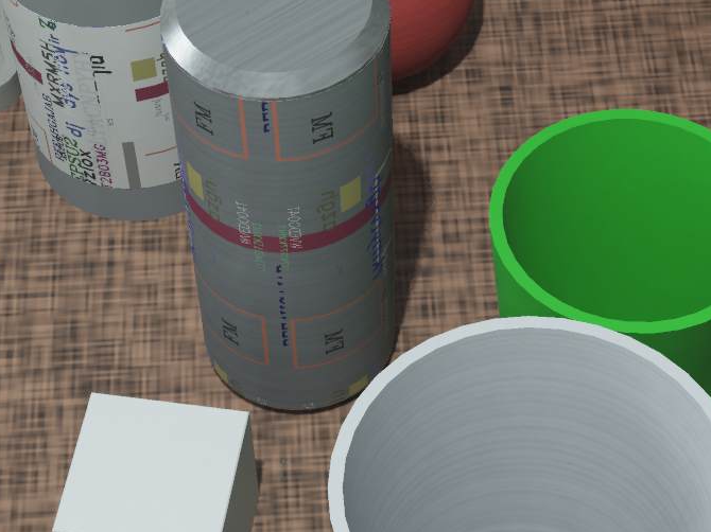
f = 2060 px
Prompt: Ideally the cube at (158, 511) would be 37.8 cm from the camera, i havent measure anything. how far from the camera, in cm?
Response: 49.5cm

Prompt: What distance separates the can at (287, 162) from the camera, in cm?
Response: 47.3cm

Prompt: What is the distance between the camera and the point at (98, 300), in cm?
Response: 58.5cm

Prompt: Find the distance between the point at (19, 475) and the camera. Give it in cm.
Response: 55cm

